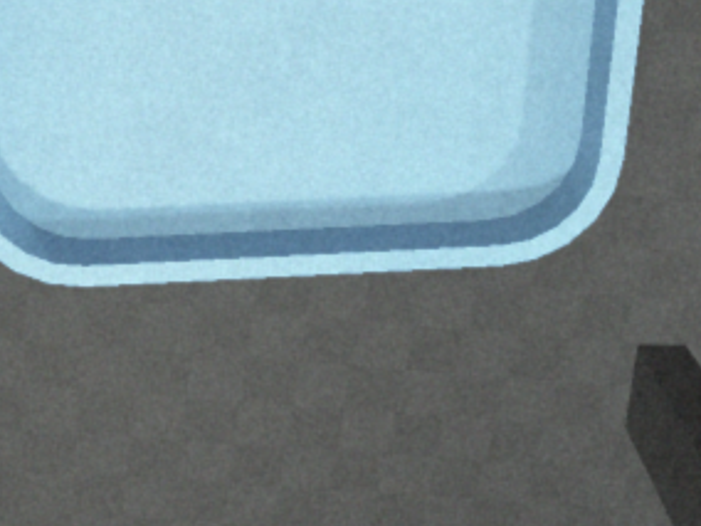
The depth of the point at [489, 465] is 410 mm.
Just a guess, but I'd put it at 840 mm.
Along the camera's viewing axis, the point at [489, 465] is 410 mm out.
